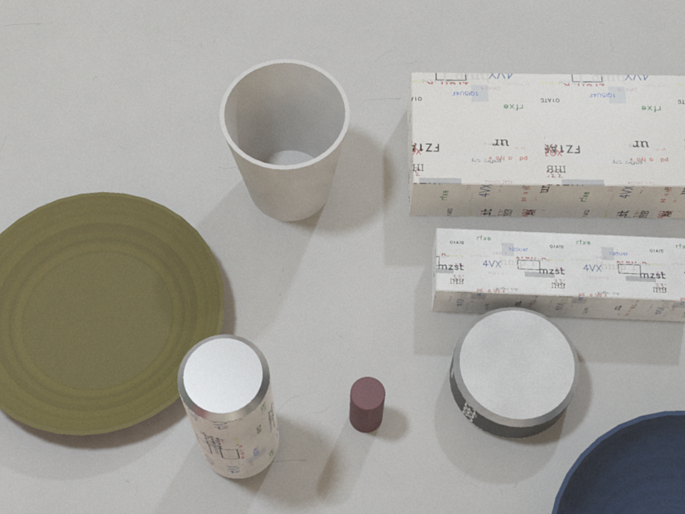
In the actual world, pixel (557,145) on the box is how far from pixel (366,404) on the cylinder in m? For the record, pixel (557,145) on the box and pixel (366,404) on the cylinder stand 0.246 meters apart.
The segment joining pixel (557,145) on the box and pixel (366,404) on the cylinder has a length of 0.246 meters.
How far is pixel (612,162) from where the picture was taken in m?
The depth of pixel (612,162) is 0.841 meters.
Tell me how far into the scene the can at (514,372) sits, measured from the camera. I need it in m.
Seen from the camera, the can at (514,372) lies at a depth of 0.786 meters.
